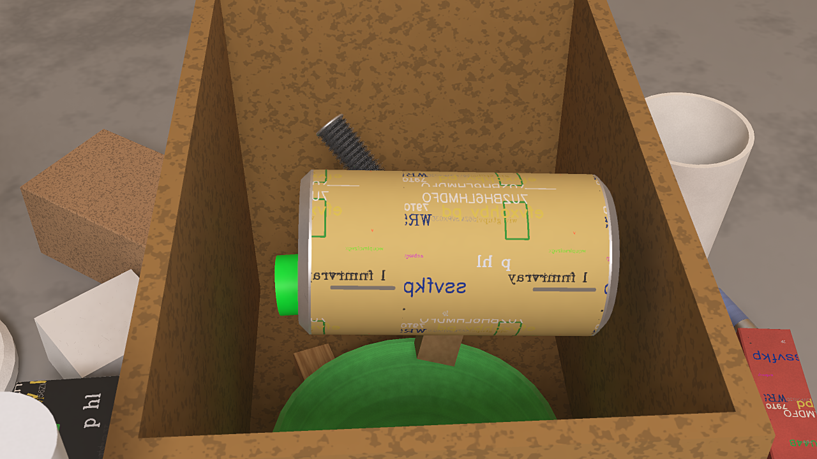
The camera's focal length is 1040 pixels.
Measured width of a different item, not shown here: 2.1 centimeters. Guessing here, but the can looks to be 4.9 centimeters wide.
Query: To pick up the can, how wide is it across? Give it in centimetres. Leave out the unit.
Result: 6.4
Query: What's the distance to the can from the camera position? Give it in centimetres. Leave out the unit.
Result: 38.9
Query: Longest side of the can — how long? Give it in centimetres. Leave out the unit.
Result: 12.1
